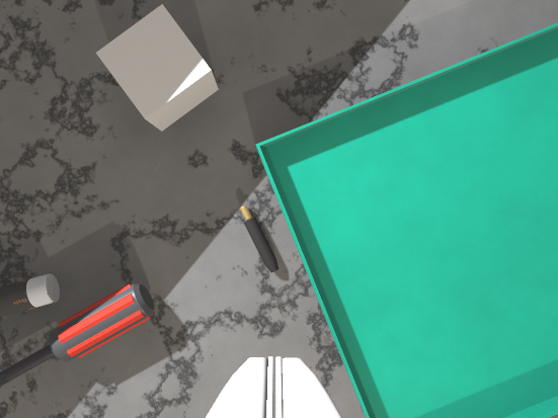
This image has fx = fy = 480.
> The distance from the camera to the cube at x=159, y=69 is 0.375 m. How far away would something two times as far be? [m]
0.75 m.
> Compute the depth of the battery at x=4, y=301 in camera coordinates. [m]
0.411 m.
